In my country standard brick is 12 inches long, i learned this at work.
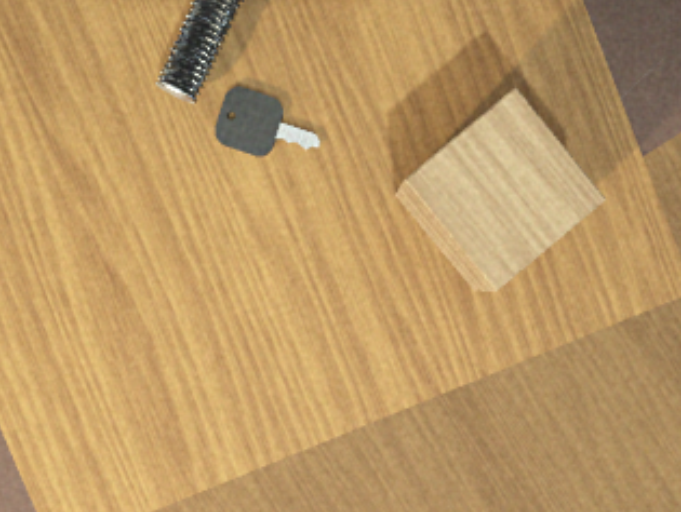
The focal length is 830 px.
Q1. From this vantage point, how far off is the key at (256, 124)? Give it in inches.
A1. 15.1

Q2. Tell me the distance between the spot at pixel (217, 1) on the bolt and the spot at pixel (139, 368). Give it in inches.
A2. 6.5

